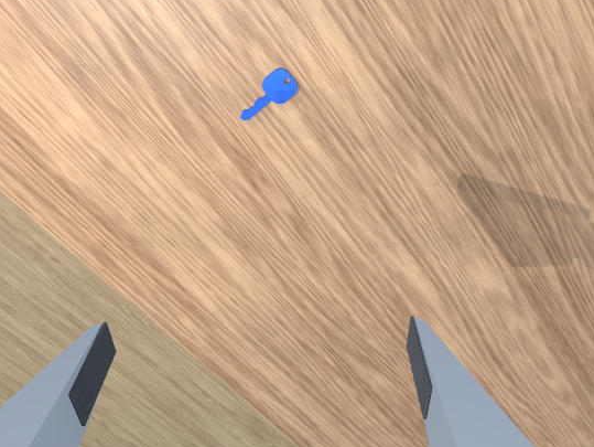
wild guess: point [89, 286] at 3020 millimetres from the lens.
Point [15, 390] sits 1853 millimetres from the camera.
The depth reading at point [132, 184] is 391 millimetres.
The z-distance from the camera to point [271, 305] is 452 millimetres.
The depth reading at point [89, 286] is 1583 millimetres.
